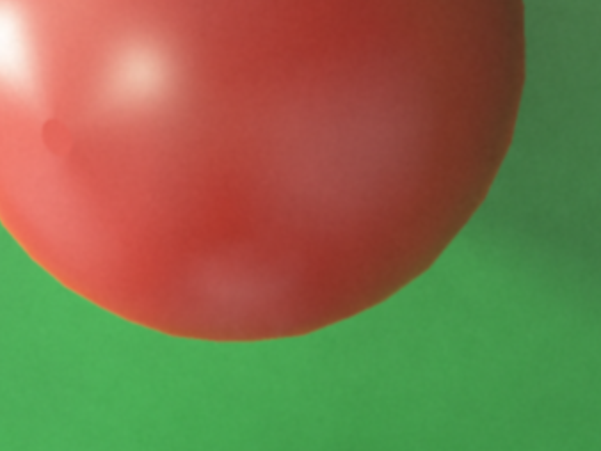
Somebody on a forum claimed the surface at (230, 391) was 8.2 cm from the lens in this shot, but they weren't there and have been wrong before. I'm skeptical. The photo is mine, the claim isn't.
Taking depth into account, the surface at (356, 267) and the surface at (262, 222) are 1 cm apart.
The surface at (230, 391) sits 14.1 cm from the camera.
